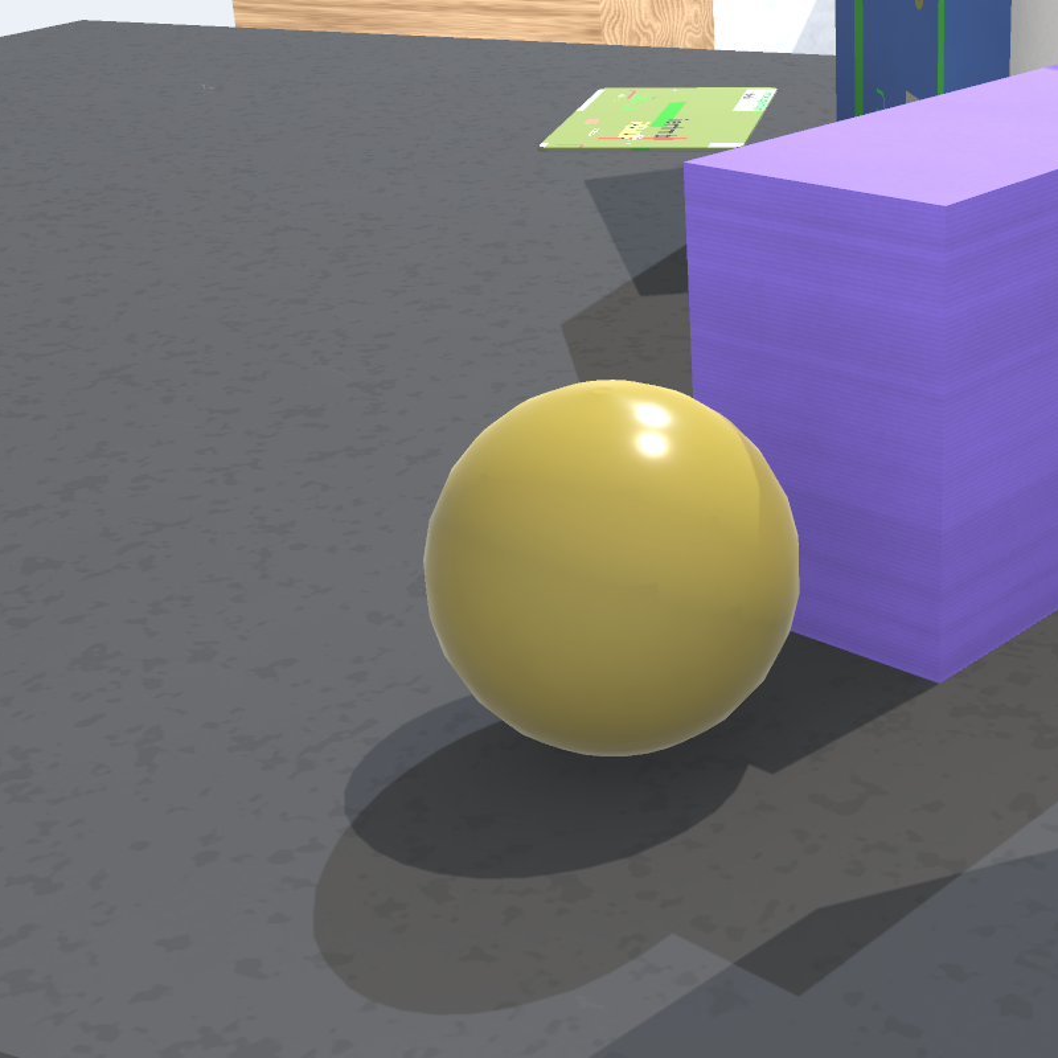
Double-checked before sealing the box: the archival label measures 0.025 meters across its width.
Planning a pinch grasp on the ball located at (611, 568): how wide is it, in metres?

0.038 meters.

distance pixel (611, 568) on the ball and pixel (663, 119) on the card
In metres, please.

0.365 meters.

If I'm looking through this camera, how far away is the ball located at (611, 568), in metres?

0.183 meters.

